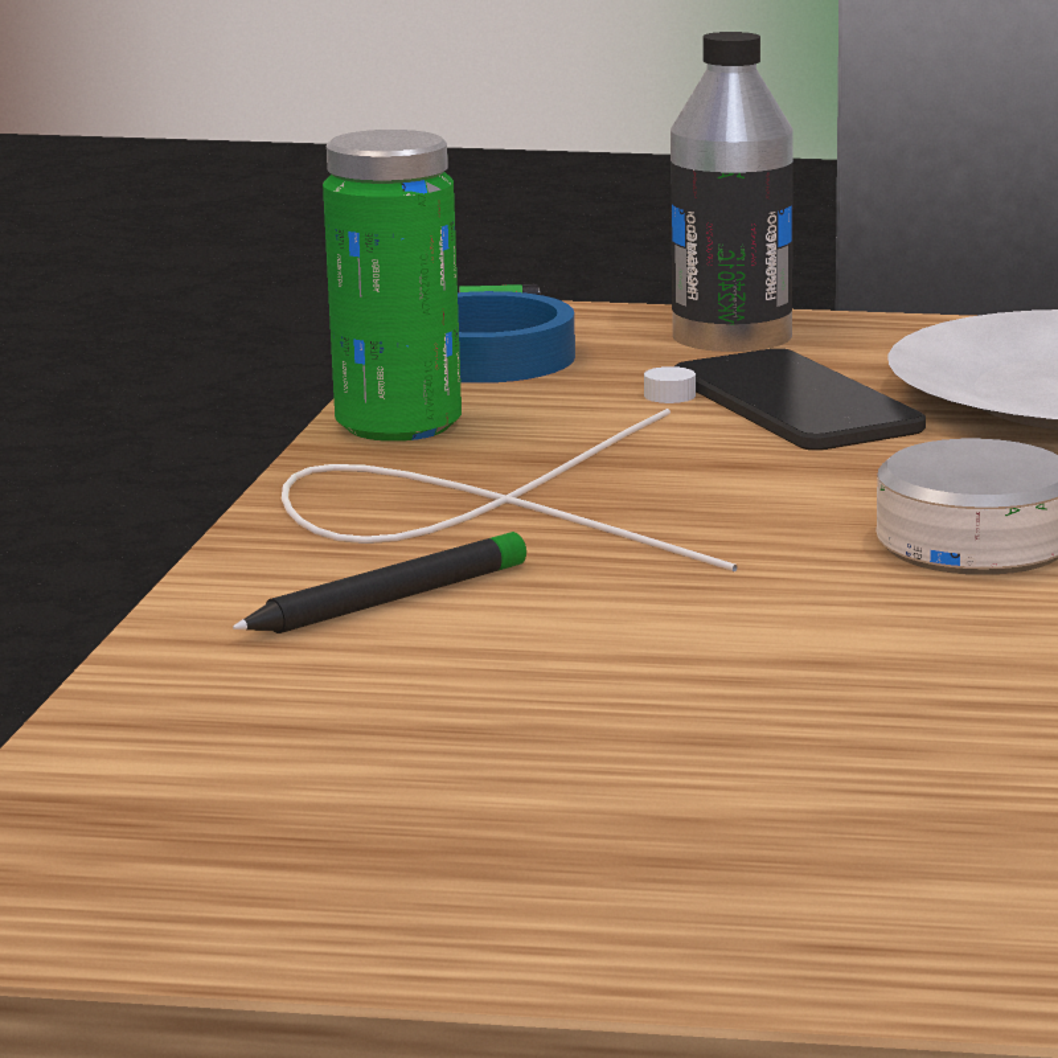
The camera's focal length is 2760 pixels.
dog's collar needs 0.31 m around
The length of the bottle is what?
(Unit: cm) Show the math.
Depth ≈ 144.0 cm
Edge pixels: (732, 32), (732, 351)
Size in pixels = 351 - 32 = 319 px
Physical size = depth · size in pixels / focal length = 144.0 · 319 / 2760 = 16.6 cm
